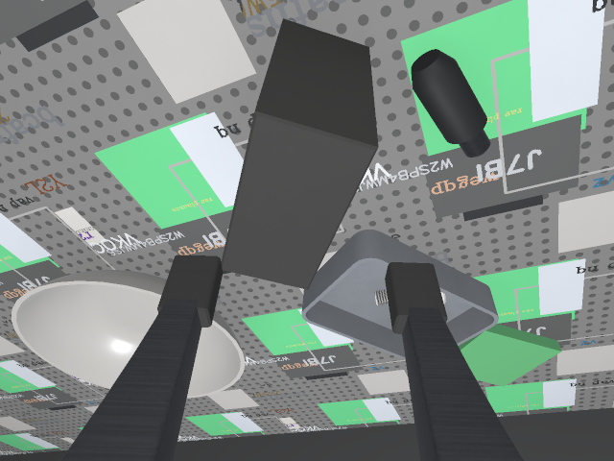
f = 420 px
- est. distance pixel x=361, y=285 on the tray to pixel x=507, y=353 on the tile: 12.9 centimeters
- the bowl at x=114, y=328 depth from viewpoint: 32.6 centimeters
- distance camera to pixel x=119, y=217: 24.5 centimeters
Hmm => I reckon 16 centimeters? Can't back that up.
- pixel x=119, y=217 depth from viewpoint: 24.5 centimeters
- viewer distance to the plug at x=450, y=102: 16.1 centimeters
